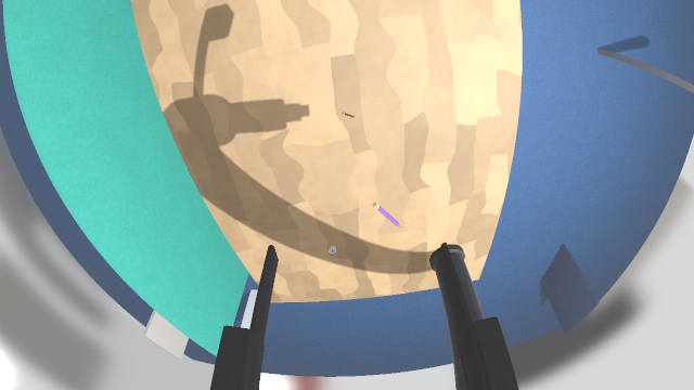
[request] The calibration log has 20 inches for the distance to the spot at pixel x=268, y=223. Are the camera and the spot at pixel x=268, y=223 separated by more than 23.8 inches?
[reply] no
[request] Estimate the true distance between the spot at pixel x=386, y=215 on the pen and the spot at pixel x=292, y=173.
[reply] It comes to 7.7 inches.
